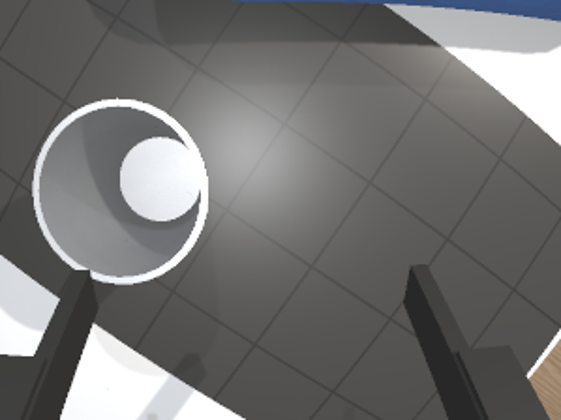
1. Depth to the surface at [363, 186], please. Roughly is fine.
approximately 28cm
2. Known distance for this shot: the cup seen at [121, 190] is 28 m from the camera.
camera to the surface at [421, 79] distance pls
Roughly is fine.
approximately 28cm
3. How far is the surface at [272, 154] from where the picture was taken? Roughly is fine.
approximately 28cm
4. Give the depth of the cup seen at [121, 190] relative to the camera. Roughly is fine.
28 m can't be right. It looks like about 28cm.
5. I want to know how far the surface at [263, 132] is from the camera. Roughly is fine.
approximately 28cm
